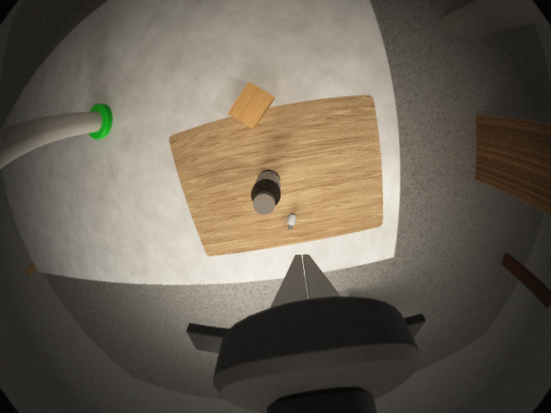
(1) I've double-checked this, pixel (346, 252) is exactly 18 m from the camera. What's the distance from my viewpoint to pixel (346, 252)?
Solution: That 18 m doesn't fit this picture. I'd estimate 18.1 inches.
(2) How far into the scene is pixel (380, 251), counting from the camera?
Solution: It's about 18.1 inches away.
